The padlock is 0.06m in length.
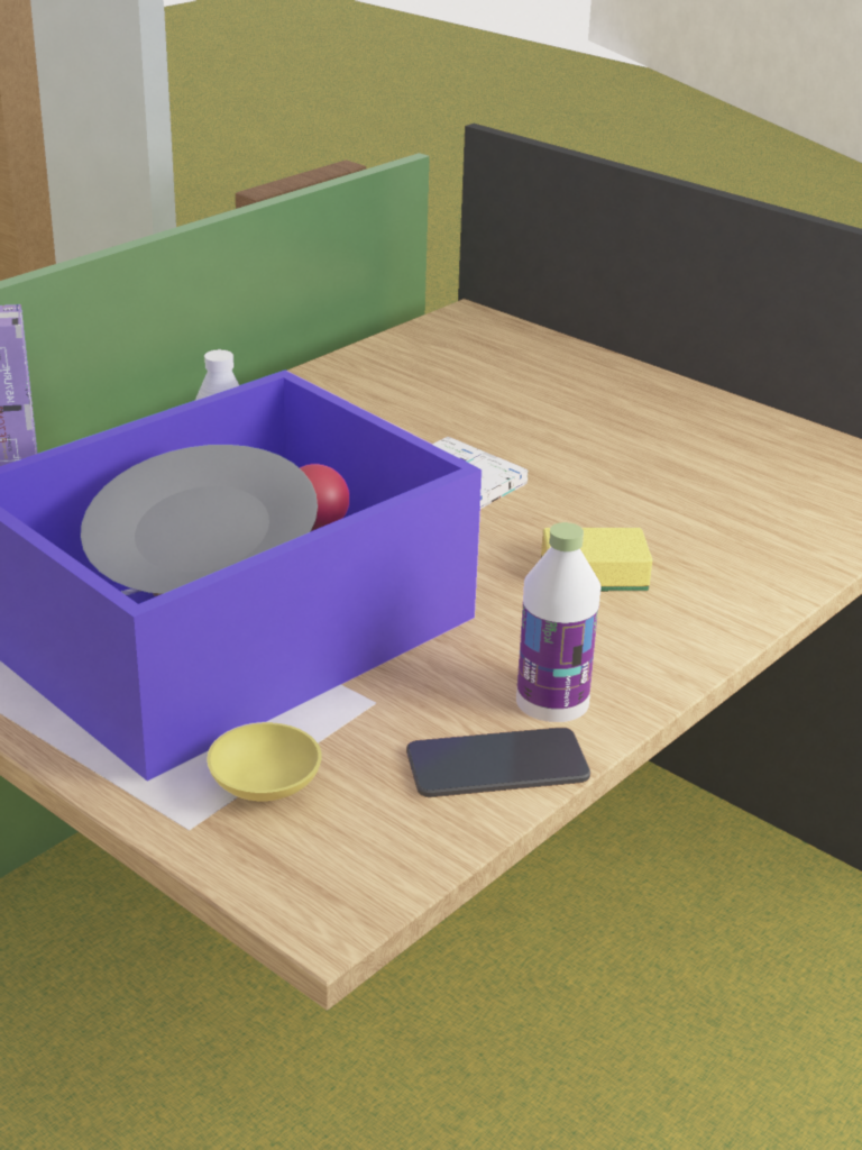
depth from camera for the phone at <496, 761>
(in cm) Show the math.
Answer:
Real size: about 15.5 cm
Edges: (411, 770), (582, 754)
Apparent size = sqrt((582 - 411)^2 + (770 - 754)^2) = 172 px
Focal length: about 1610 px
Depth = focal length * real size / apparent size = 1610 * 15.5 / 172 = 145.1 cm
